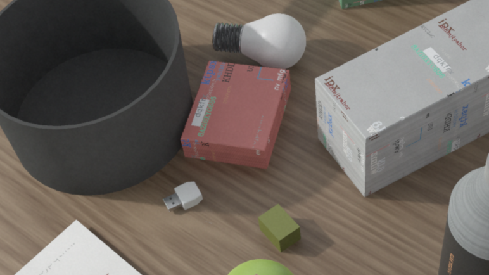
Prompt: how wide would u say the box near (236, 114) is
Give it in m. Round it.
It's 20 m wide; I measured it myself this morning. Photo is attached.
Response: Roughly 0.08 m. The 20 m figure must have the wrong number or unit.

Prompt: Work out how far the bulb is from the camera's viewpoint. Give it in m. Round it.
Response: About 0.78 m.

